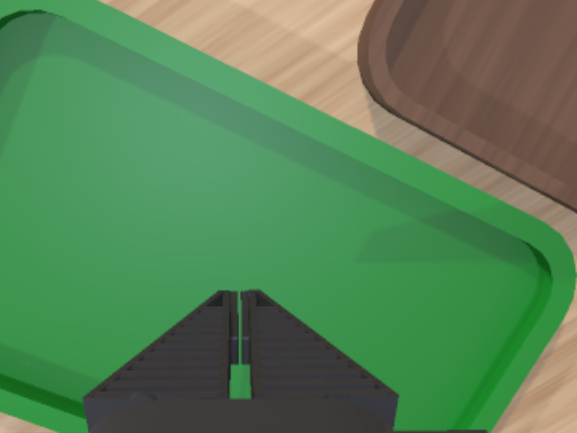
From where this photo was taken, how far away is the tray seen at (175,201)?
6.6 inches
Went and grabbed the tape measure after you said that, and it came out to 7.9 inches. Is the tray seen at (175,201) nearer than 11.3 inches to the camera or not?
Yes
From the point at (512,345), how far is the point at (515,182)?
2.4 inches
